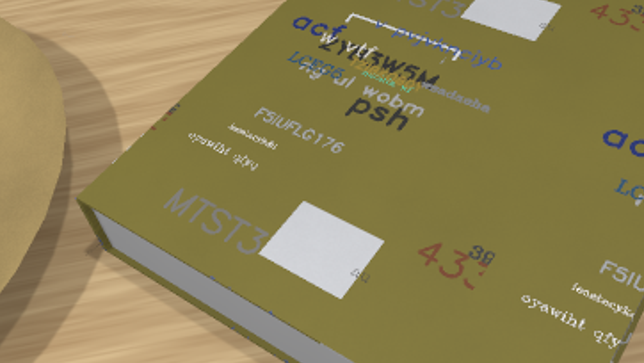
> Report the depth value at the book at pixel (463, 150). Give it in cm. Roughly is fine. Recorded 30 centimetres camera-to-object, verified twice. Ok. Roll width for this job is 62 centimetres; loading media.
Using the given value, 30 centimetres.
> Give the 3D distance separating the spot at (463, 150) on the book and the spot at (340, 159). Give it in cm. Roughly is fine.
I get 5 centimetres.
